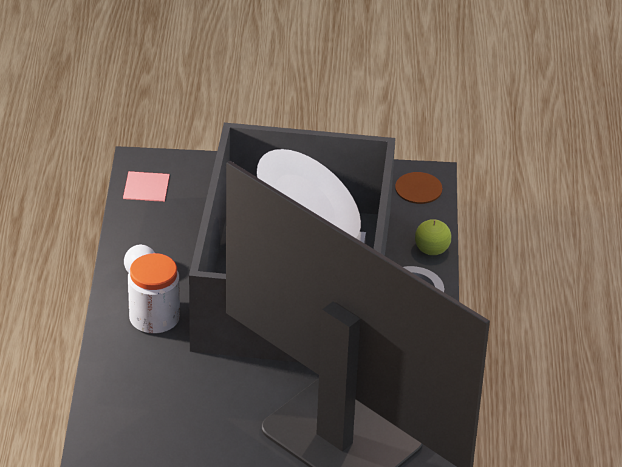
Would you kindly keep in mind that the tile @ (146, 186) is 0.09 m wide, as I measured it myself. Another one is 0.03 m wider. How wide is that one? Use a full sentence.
That comes to 0.12 m.

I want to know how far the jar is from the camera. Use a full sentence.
Seen from the camera, the jar lies at a depth of 4.26 m.

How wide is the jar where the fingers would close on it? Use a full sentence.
Measured across, the jar comes to 0.1 m.

